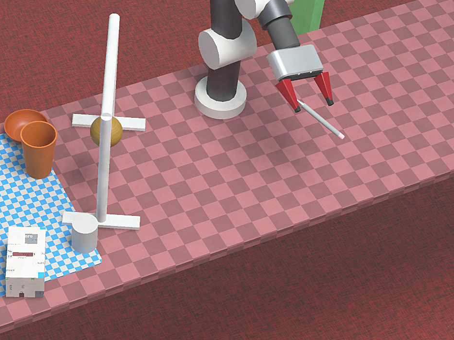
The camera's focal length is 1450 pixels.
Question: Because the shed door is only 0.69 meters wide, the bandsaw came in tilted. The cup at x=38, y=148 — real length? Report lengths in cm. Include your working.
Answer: Distance from the camera: about 304.2 cm
Edge pixels: (38, 120), (38, 178)
Span in the image = 178 - 120 = 58 px
True span = distance from the camera * span in the image / focal length = 304.2 * 58 / 1450 = 12.2 cm
